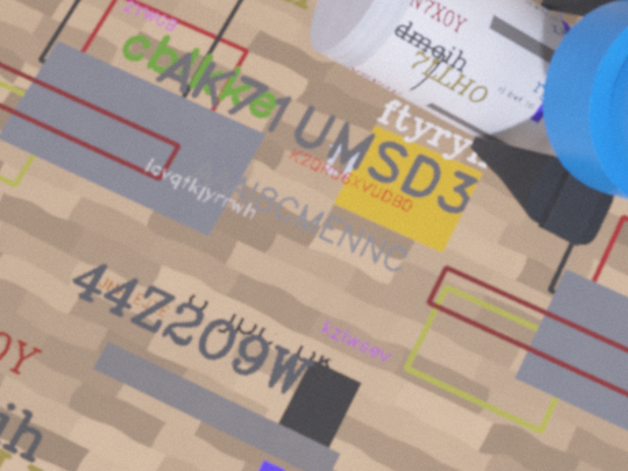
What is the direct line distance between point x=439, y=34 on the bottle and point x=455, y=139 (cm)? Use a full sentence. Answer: As the crow flies, point x=439, y=34 on the bottle to point x=455, y=139 is 26 centimeters.
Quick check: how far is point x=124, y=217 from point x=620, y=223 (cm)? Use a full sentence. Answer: Between point x=124, y=217 and point x=620, y=223, the distance is 28.8 centimeters.
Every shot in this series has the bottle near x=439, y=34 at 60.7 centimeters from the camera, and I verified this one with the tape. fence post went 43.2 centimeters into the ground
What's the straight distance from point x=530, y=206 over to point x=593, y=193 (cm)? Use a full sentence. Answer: The Euclidean distance from point x=530, y=206 to point x=593, y=193 measures 2.4 centimeters.
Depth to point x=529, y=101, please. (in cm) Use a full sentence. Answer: The camera is separated from point x=529, y=101 by 62.7 centimeters.
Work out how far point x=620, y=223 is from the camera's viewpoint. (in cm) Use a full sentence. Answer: Point x=620, y=223 has a depth from the camera of 81.8 centimeters.
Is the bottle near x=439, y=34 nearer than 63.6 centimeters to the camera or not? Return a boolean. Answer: True
